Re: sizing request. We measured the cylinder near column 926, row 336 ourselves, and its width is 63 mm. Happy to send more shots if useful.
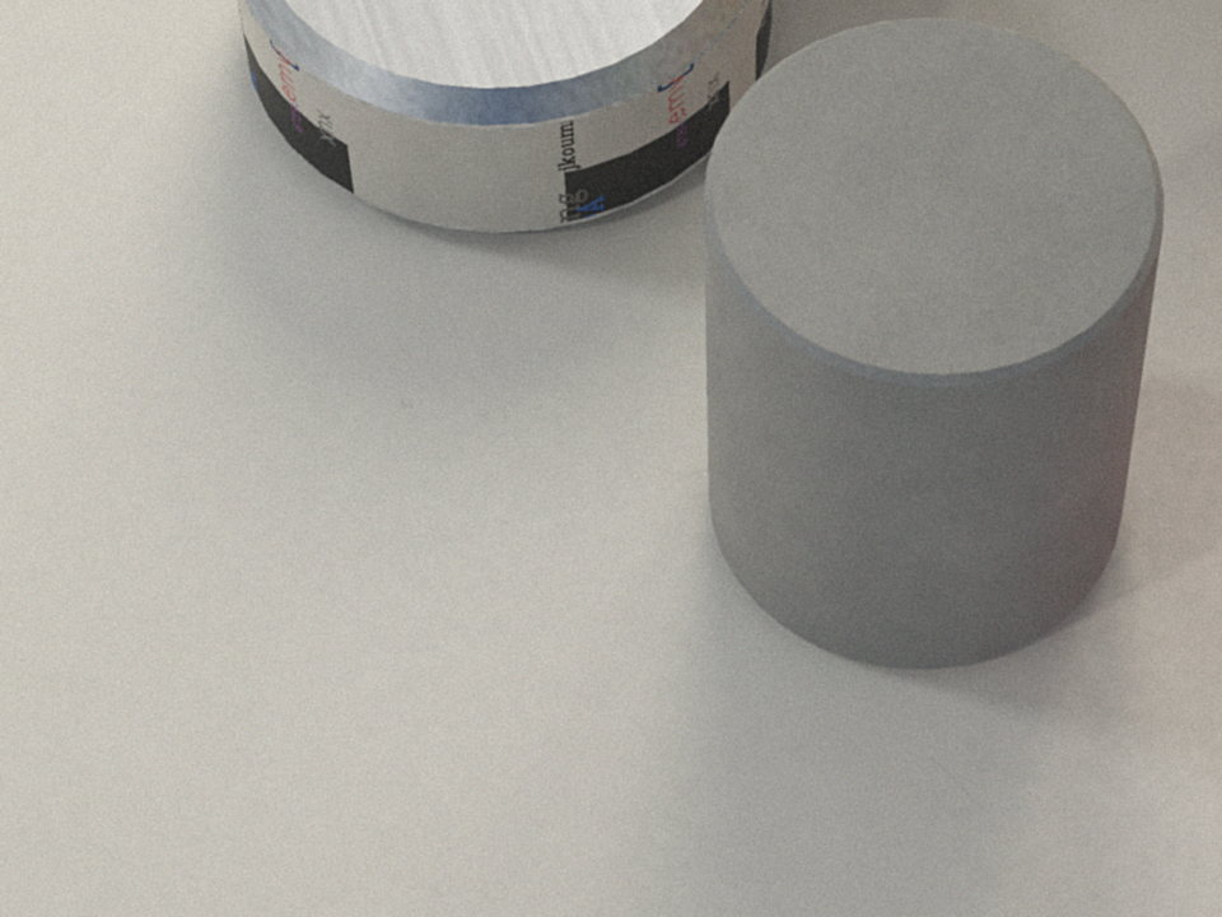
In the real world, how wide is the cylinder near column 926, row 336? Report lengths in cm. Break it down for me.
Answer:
True span ≈ 6.3 cm (your figure)
Answer: 6.3 cm
